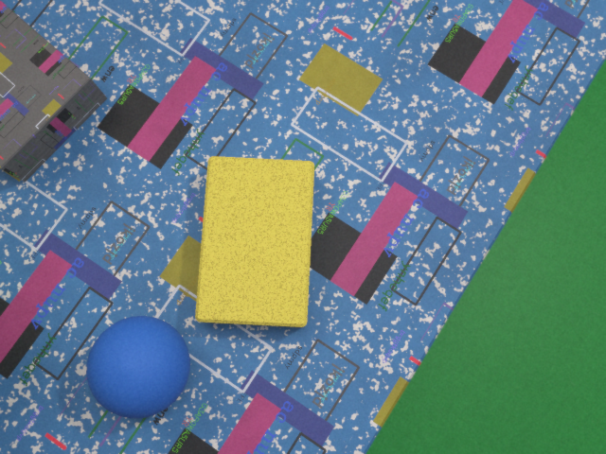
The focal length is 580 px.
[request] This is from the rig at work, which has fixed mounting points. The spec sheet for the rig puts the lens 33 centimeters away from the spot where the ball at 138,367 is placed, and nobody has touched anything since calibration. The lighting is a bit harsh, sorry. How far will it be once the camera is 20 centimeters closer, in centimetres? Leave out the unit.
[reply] 13
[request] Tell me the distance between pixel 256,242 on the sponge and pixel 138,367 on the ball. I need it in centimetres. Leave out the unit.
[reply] 10.6
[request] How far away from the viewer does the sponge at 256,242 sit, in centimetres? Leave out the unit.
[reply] 37.8
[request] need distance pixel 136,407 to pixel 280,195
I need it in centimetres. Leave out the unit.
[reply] 15.8
